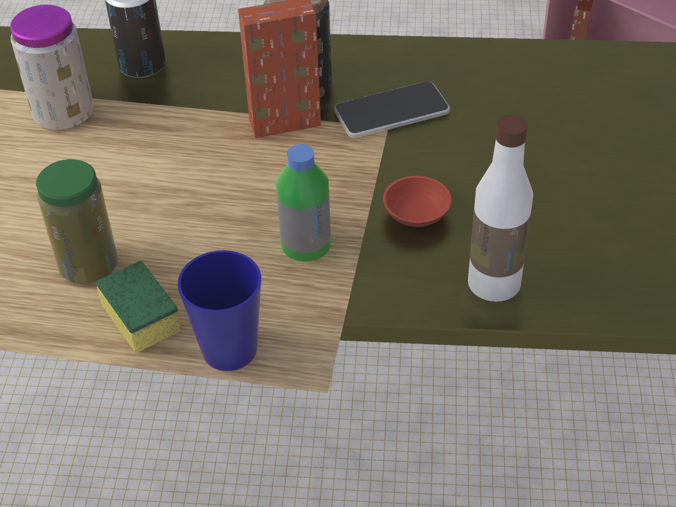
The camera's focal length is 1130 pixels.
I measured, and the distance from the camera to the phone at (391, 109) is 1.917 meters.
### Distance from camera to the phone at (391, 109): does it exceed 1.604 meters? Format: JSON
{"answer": true}

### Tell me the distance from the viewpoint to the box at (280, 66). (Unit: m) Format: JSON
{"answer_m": 1.798}

